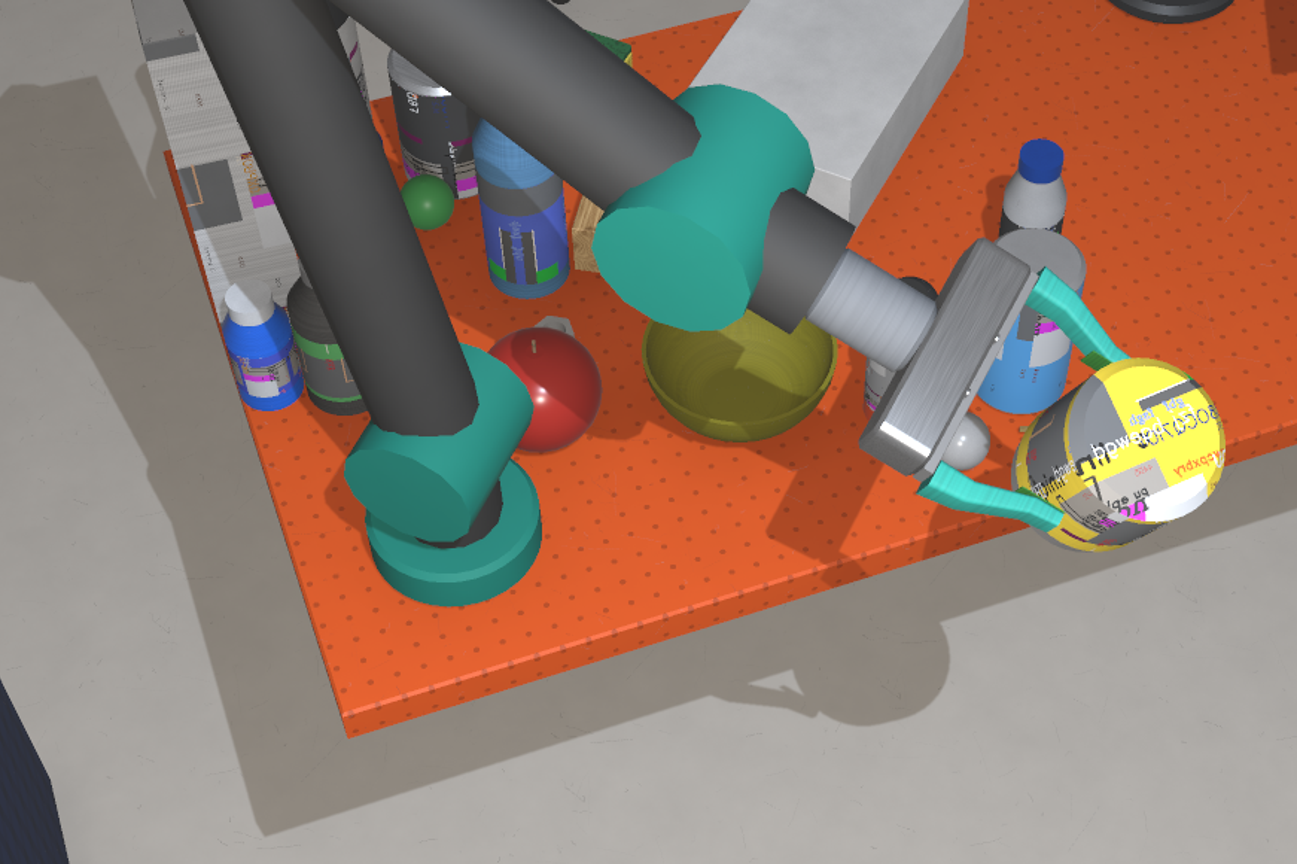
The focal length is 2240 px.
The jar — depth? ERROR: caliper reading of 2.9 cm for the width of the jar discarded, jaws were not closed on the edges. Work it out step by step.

Physical span ≈ 9.9 cm
Endpoints: (1039, 495), (1214, 405)
Span in pixels = √((1214 - 1039)² + (495 - 405)²) = 197 px
Depth = focal length · physical span / span in pixels = 2240 · 9.9 / 197 = 112.6 cm
